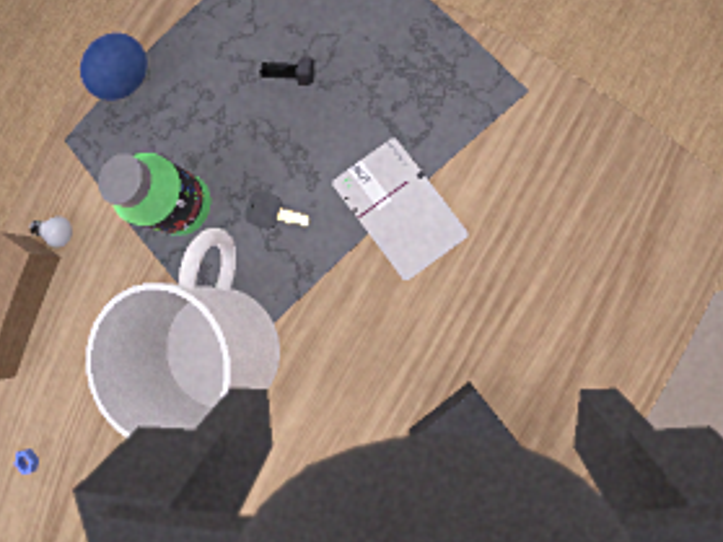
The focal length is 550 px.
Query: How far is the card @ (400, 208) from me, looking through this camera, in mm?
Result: Estimated at 375mm.
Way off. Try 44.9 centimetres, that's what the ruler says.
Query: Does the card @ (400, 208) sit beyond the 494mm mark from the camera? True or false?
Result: false
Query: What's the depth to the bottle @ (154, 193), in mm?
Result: That's 377mm.
